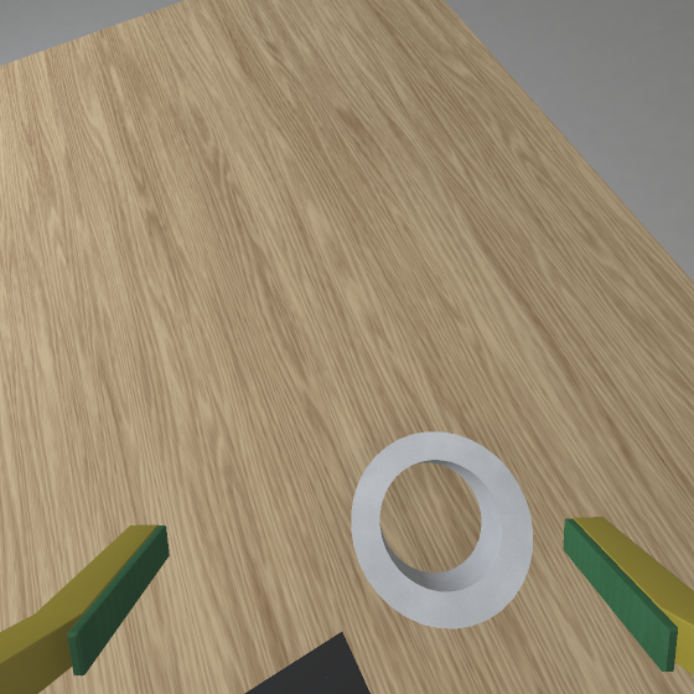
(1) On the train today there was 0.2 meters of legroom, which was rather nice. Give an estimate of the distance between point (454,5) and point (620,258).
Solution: 2.201 meters
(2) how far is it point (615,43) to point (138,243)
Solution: 2.279 meters
